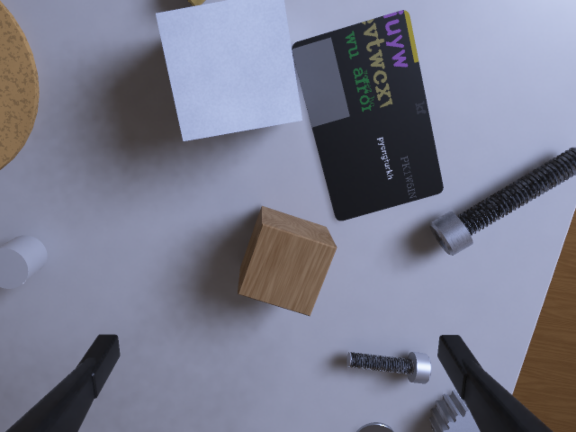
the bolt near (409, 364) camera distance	24.3 centimeters
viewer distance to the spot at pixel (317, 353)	25 centimeters
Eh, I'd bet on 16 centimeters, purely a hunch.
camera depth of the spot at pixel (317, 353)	25 centimeters
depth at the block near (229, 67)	16.9 centimeters
